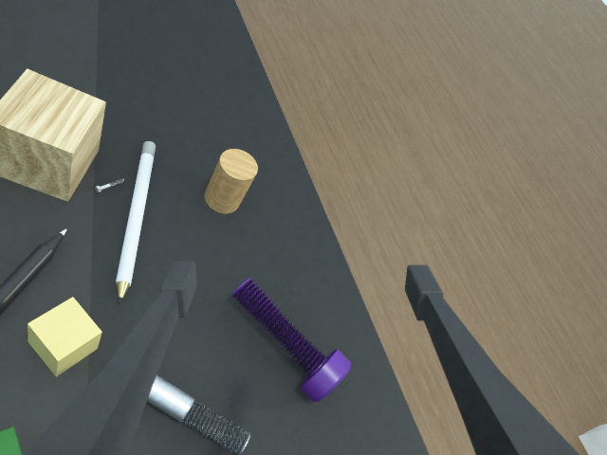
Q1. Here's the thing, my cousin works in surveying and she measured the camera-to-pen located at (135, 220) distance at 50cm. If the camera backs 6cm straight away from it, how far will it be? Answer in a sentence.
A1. That comes to 56cm.

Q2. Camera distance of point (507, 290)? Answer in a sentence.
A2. It's 238cm away.

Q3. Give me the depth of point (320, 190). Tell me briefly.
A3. 224cm.

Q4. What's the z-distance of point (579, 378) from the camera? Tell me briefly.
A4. 226cm.

